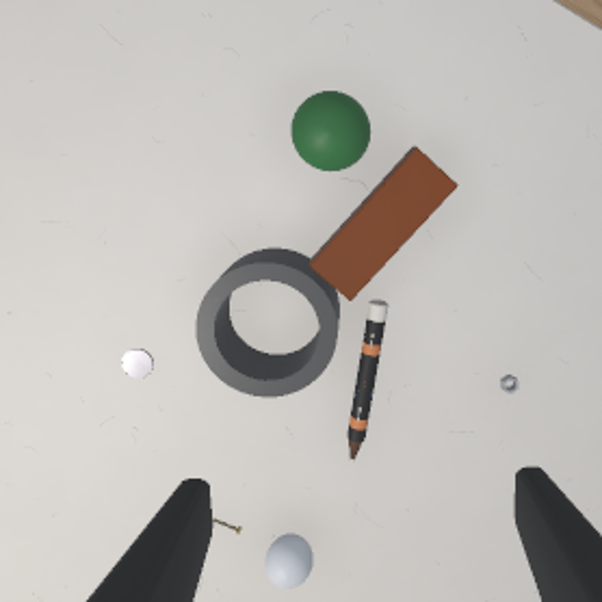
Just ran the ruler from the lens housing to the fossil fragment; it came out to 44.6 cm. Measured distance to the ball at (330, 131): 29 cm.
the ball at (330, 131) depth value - 29 cm
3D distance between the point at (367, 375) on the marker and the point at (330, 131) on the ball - 16 cm
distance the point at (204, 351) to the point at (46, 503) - 18.1 cm
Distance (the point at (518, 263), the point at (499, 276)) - 1.5 cm
